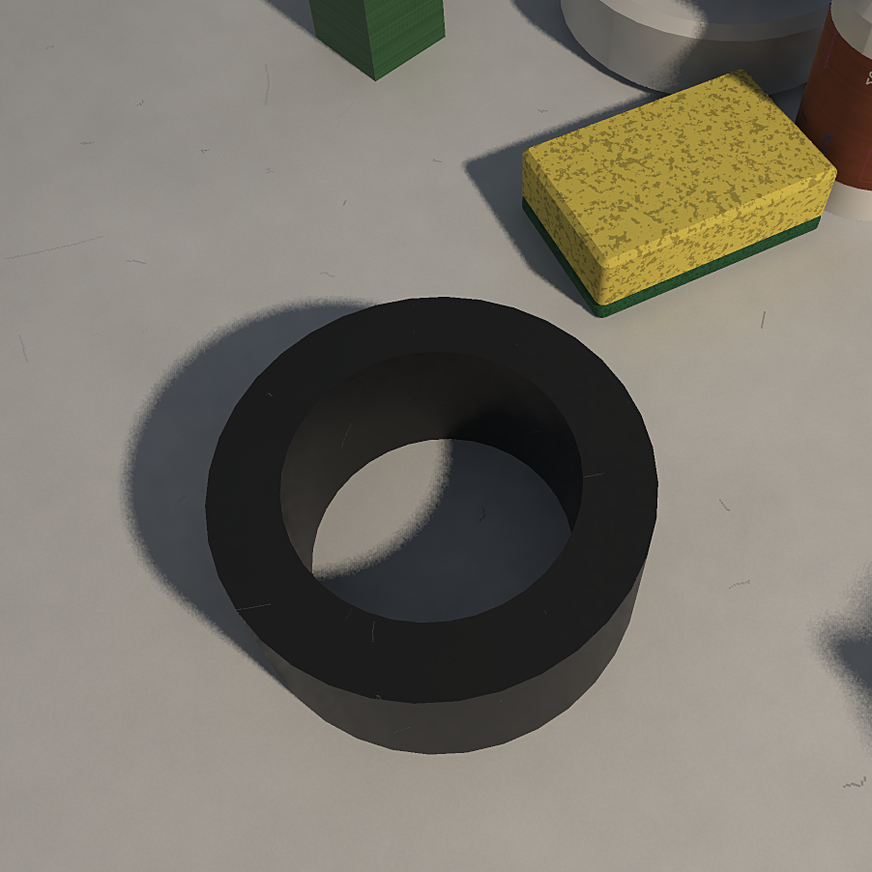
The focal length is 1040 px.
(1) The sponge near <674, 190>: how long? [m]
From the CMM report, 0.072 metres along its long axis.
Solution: 0.072 metres
